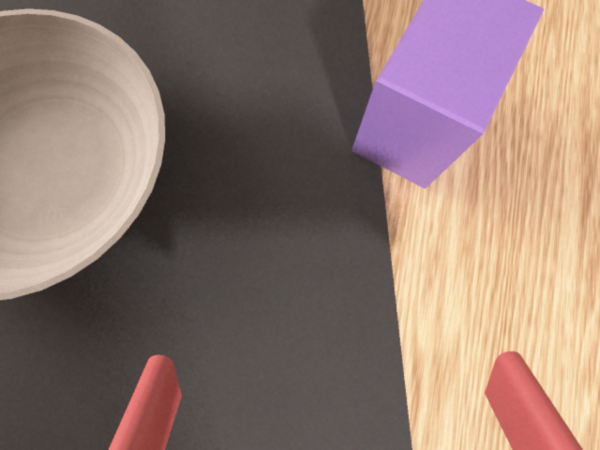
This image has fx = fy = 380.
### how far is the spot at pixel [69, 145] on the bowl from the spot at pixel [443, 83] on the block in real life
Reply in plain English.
The segment joining the spot at pixel [443, 83] on the block and the spot at pixel [69, 145] on the bowl has a length of 7.7 inches.

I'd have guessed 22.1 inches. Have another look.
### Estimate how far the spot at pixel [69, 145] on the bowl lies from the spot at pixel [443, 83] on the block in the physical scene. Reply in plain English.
Going straight from the spot at pixel [443, 83] on the block to the spot at pixel [69, 145] on the bowl covers 7.7 inches.

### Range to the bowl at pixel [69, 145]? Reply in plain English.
Seen from the camera, the bowl at pixel [69, 145] lies at a depth of 8.3 inches.

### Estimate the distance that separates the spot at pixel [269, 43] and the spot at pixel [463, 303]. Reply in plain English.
The segment joining the spot at pixel [269, 43] and the spot at pixel [463, 303] has a length of 7.4 inches.

